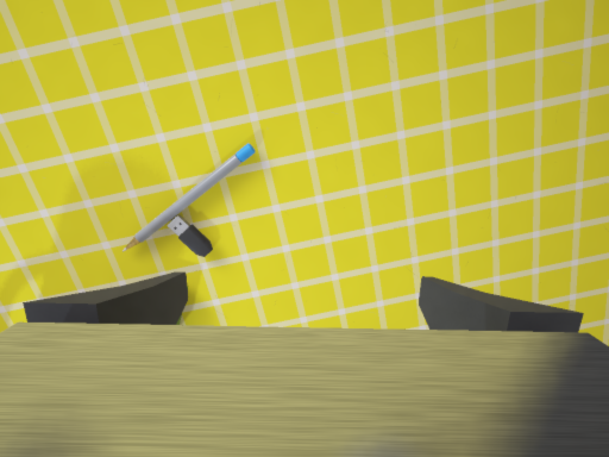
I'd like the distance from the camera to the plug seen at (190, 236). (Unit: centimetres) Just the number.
24.5
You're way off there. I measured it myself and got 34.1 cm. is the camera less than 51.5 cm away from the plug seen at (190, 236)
yes
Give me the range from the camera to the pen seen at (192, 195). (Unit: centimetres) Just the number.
32.9
